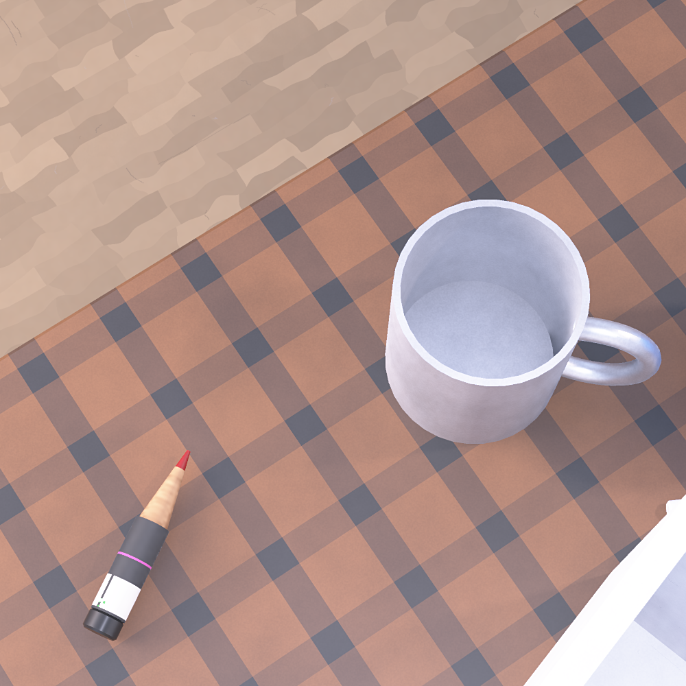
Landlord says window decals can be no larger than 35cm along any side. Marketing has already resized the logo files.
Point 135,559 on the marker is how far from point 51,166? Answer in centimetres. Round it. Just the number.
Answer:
97
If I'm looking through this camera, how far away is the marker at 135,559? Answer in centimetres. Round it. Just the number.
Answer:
72
